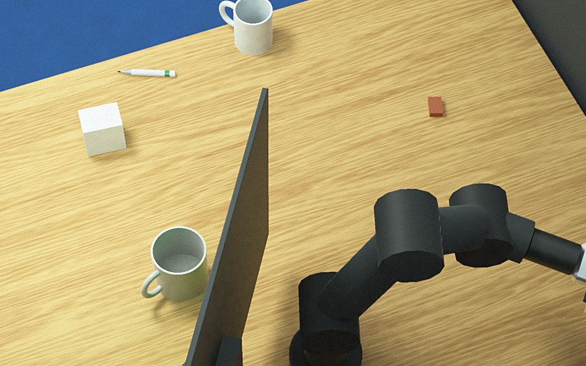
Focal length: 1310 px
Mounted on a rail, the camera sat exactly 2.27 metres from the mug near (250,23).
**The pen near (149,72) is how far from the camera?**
~2.3 metres.

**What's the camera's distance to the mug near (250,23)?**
2.27 metres.

